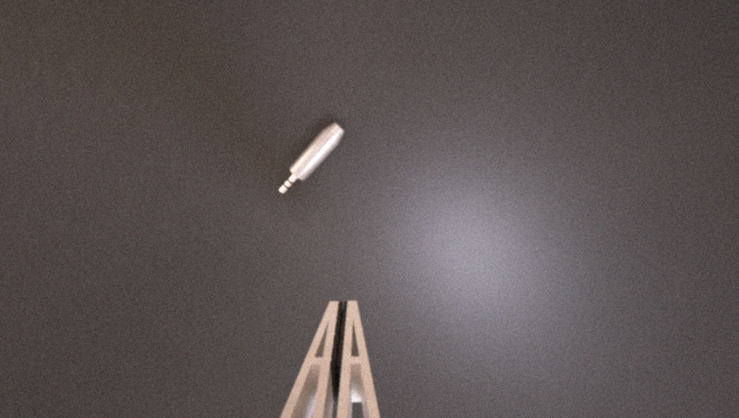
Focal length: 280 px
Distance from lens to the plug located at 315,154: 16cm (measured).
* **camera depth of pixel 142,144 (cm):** 17
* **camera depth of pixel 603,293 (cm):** 20
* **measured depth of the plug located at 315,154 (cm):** 16
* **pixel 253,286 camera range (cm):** 21
